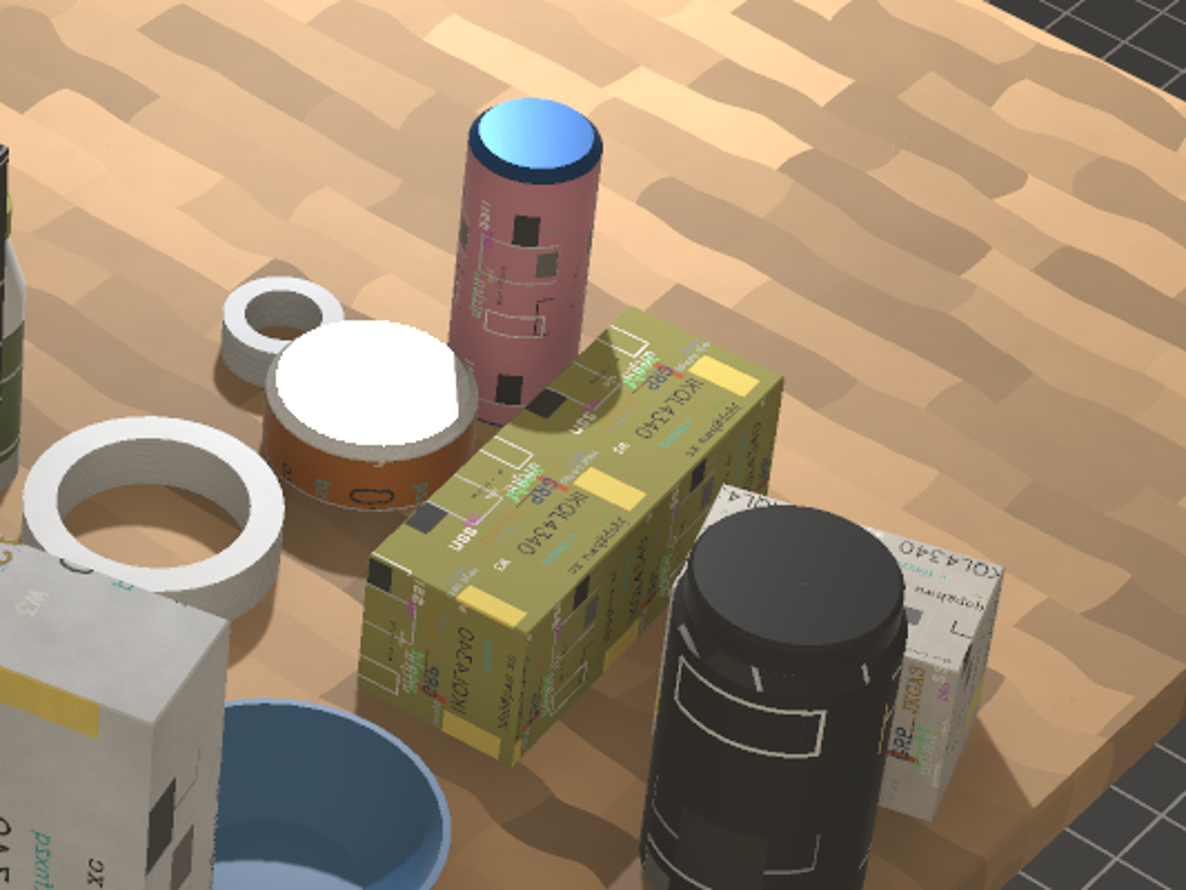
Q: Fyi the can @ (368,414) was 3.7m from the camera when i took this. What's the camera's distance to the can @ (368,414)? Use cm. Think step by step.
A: Depth = 370.0 cm (as stated)
There's nothing to calculate: the depth is 370.0 cm.
